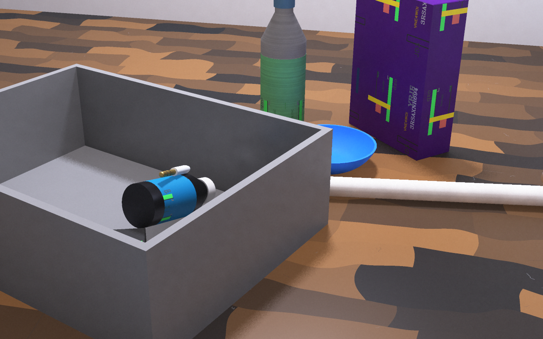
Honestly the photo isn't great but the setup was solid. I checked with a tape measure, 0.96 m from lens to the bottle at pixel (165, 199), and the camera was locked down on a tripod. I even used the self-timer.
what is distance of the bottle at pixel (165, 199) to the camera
0.96 m
